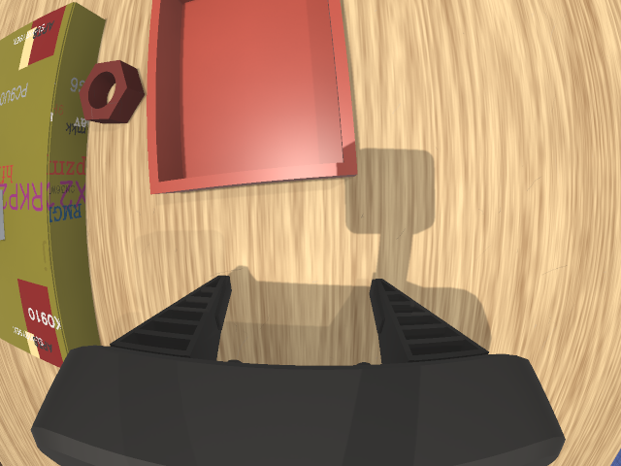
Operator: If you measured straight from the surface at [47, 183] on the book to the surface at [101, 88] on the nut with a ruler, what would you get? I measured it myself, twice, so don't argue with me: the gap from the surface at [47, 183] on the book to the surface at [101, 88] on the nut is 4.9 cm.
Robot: 4.9 cm.
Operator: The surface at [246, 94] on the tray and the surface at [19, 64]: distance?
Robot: Approx. 12.5 cm.
